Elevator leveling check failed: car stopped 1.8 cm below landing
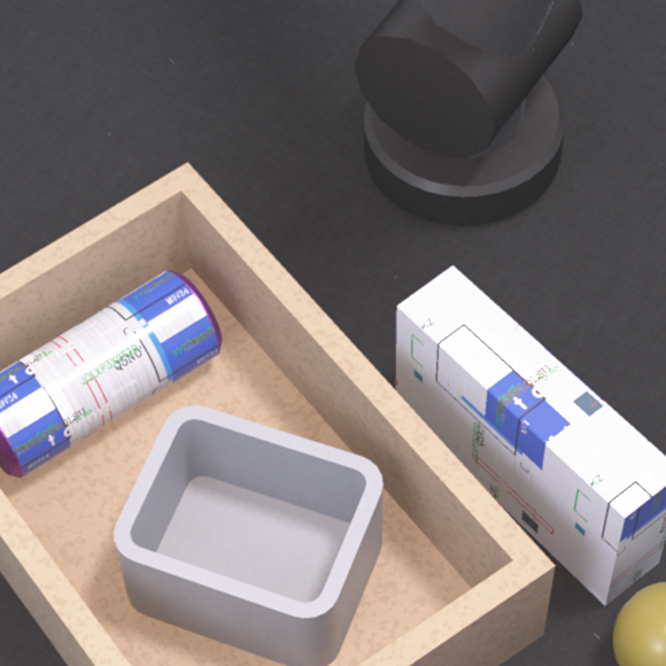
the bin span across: 12.5 cm
